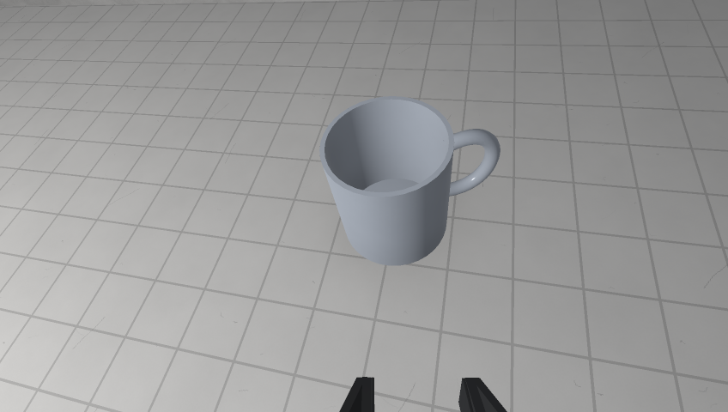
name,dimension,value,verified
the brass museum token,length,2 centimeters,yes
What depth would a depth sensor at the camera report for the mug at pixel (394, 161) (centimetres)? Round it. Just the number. 30
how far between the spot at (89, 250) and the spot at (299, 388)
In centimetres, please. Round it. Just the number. 22
